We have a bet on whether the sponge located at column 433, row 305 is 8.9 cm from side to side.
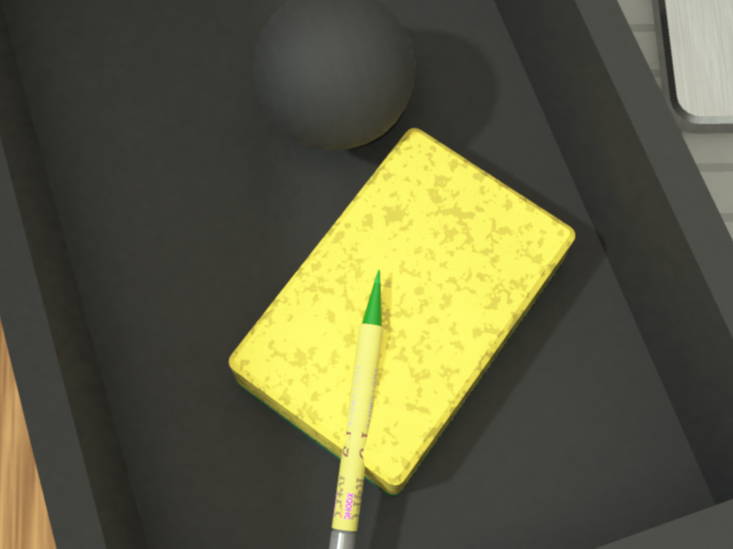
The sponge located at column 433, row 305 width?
The sponge located at column 433, row 305: about 6.7 cm.

